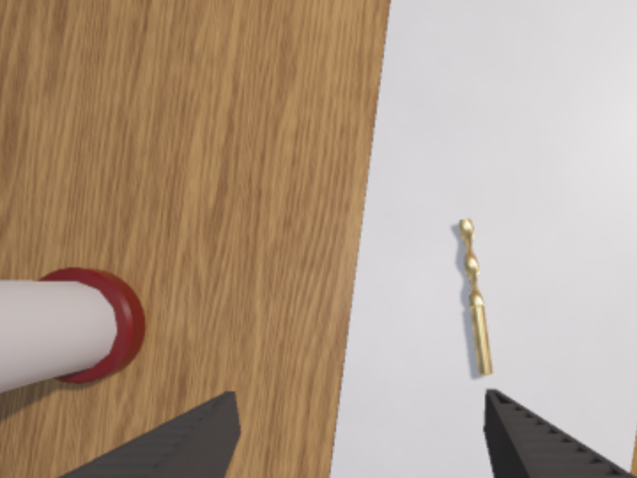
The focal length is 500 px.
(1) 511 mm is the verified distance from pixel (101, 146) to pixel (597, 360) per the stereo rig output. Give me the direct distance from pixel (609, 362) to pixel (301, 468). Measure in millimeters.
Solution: 310 mm
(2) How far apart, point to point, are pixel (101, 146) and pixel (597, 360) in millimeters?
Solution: 511 mm
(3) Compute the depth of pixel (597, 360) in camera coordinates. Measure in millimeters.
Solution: 417 mm
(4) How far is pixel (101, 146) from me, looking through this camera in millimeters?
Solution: 528 mm
